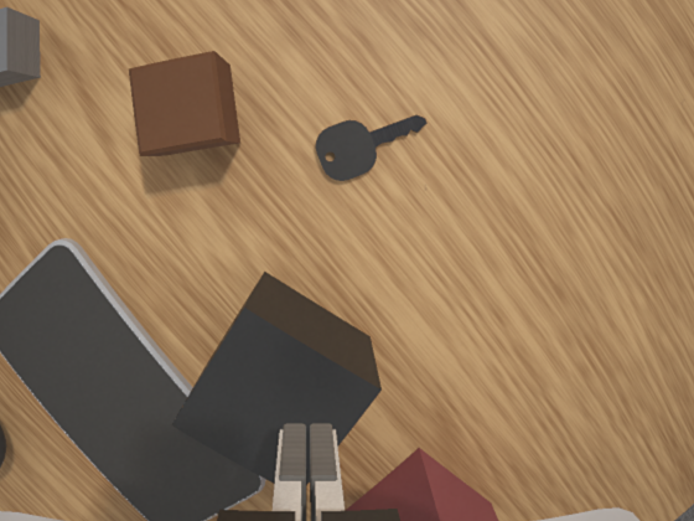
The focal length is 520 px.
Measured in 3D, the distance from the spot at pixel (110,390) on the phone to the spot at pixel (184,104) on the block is 139mm.
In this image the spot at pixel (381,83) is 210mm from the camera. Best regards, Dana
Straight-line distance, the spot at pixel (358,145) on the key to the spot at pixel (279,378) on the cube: 99mm.
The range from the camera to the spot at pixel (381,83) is 210mm.
